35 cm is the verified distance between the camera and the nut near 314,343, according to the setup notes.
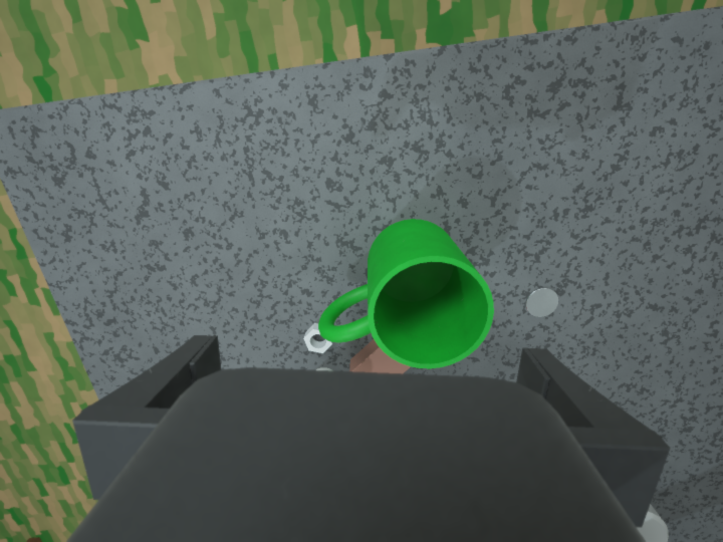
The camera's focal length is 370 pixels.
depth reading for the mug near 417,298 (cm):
33
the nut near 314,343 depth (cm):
35
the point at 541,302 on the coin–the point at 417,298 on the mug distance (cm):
11
